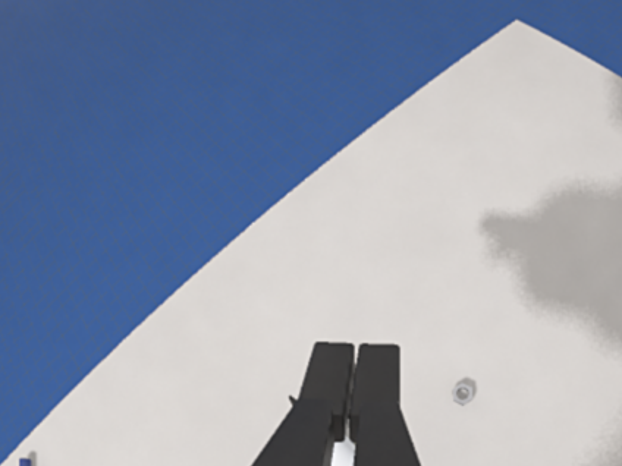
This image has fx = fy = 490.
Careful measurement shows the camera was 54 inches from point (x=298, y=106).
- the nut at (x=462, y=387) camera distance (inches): 9
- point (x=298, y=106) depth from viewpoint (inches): 54
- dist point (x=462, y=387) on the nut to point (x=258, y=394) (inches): 4
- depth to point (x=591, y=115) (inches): 12
